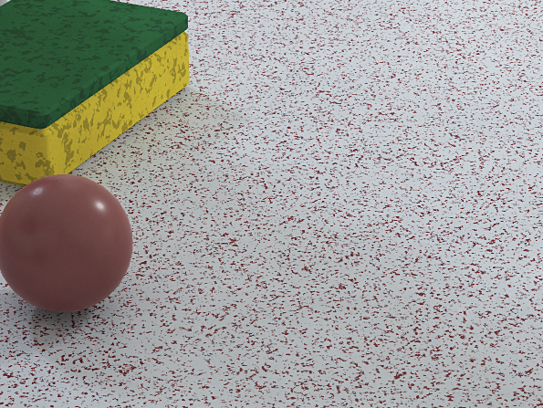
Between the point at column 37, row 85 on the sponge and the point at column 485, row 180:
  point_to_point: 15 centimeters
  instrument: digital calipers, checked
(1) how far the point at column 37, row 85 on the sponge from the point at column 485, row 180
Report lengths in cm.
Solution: 15 centimeters.
